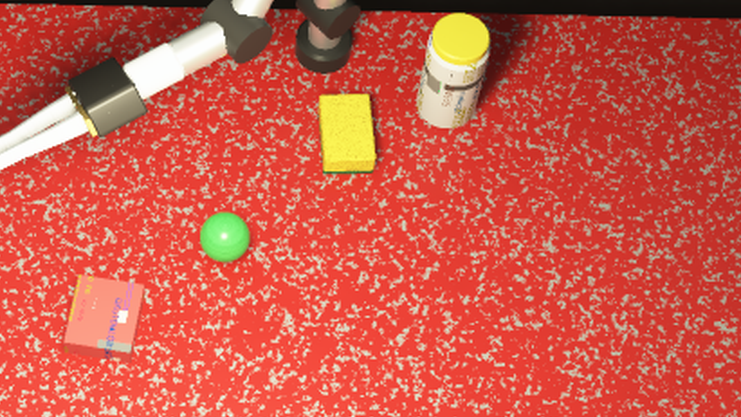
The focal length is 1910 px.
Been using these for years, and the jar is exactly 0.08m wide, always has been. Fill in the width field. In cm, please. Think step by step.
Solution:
True size = 8.0 cm (as stated)
Answer: 8.0 cm
